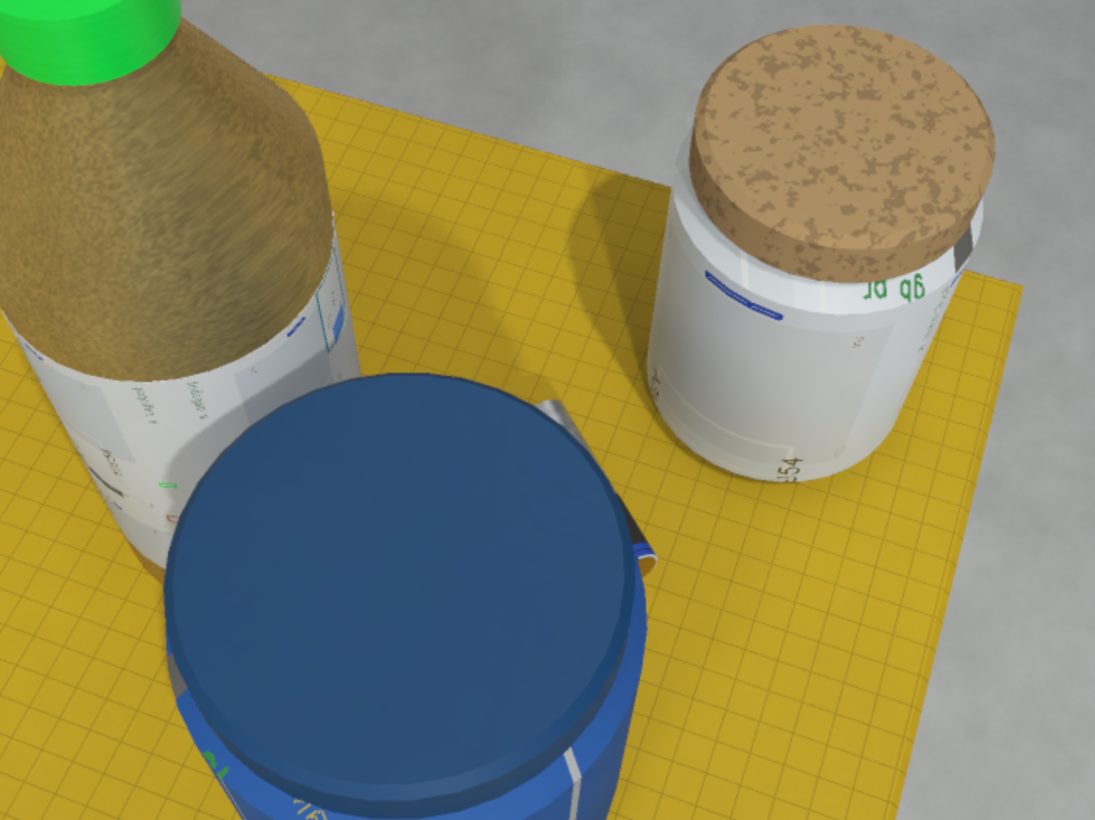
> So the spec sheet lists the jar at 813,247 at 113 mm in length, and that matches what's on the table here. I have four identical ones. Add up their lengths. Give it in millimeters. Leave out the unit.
452
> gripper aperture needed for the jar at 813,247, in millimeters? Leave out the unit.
67
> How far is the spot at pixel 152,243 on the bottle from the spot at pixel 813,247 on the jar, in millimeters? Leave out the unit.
133
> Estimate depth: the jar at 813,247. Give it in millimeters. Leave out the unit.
288
